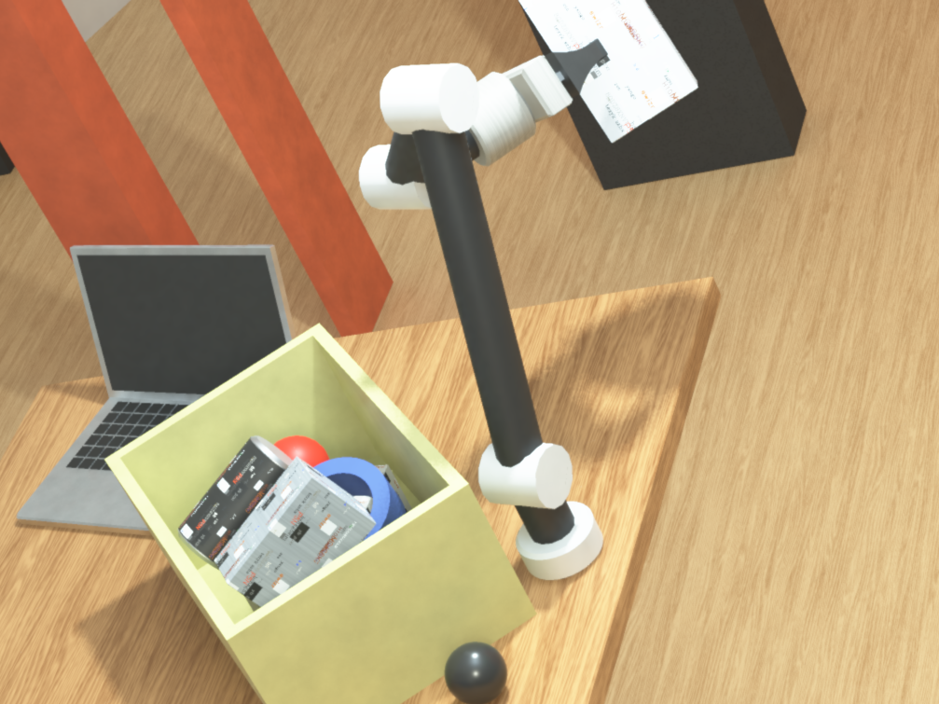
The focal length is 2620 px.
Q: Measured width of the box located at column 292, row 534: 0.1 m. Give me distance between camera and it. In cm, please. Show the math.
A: True size ~ 10.0 cm, as given
Endpoints: (253, 511), (323, 566)
Size in the image = sqrt((323 - 253)**2 + (566 - 511)**2) = 89 px
Depth = focal length * true size / size in the image = 2620 * 10.0 / 89 = 294.4 cm
